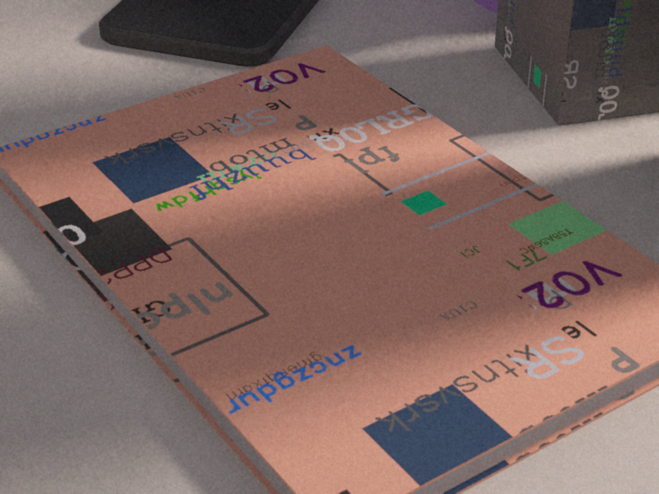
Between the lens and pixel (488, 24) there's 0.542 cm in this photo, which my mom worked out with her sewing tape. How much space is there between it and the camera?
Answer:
It looks closer to 0.542 meters, so I'd double-check that 0.542 cm.
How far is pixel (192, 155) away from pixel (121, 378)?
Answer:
About 0.104 meters, straight-line.
